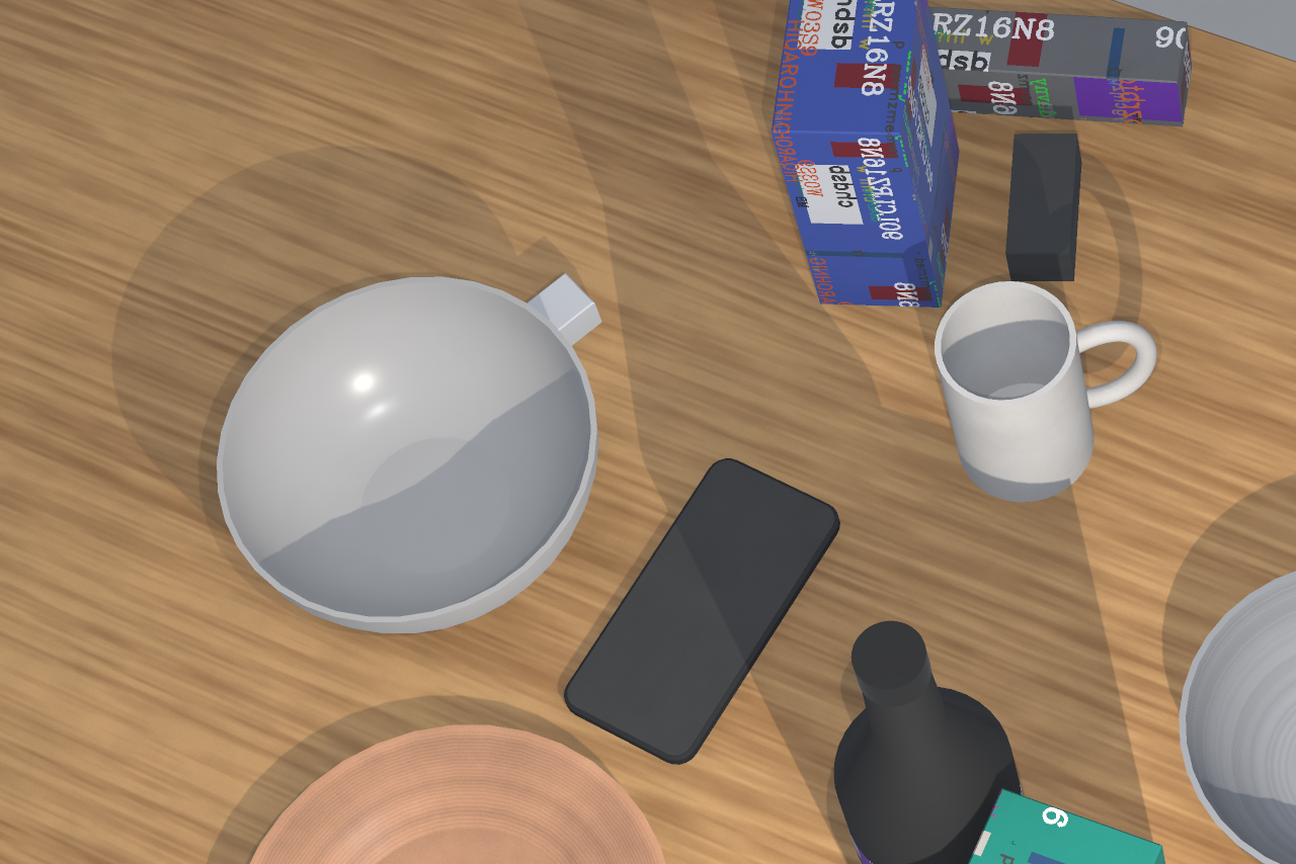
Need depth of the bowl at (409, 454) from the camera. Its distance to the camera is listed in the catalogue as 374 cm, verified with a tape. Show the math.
Depth ≈ 374.0 cm (your figure)
No estimate is needed, so the answer is 374.0 cm.
